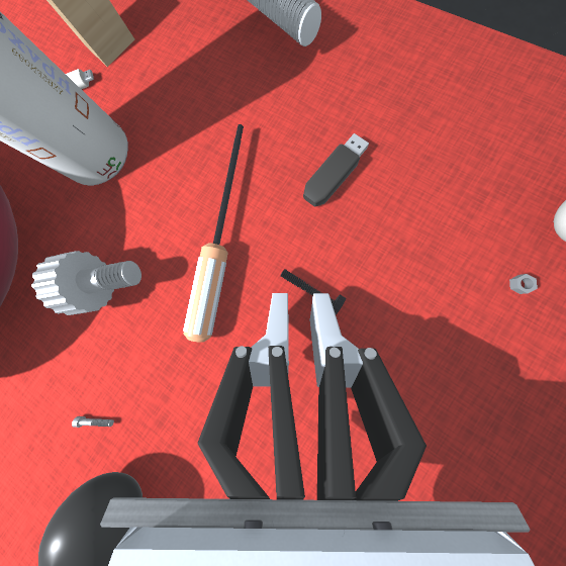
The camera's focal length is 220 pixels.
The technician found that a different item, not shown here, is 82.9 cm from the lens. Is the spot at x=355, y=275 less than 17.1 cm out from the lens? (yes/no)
Yes
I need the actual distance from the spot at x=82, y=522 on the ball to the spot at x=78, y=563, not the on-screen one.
~1.4 cm
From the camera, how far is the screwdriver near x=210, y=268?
The screwdriver near x=210, y=268 sits about 13.5 cm away.
